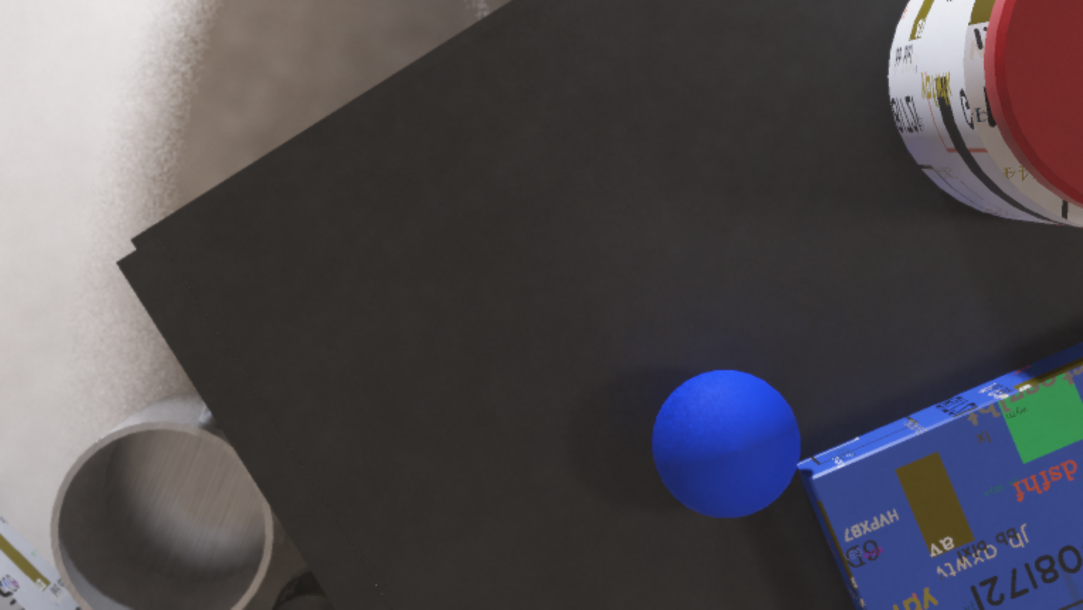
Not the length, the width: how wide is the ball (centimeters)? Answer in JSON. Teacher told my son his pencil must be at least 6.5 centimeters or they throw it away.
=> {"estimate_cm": 4.2}
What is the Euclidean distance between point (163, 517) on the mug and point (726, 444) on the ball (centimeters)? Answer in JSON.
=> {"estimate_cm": 39.3}
